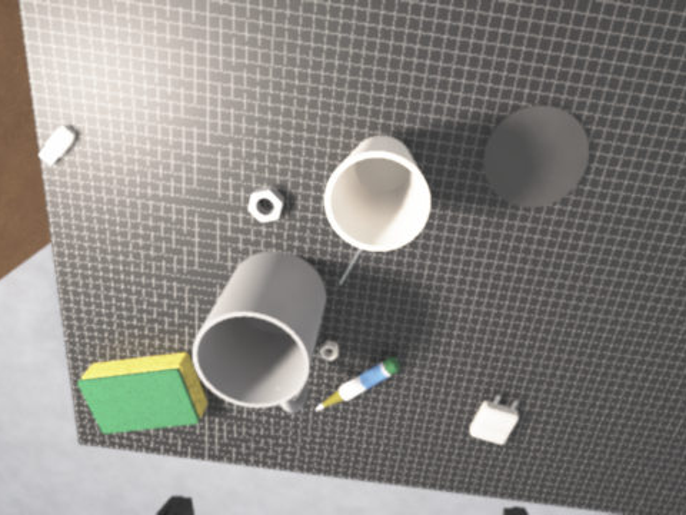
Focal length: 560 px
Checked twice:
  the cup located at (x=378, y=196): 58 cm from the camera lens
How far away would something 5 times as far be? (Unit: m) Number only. 2.9
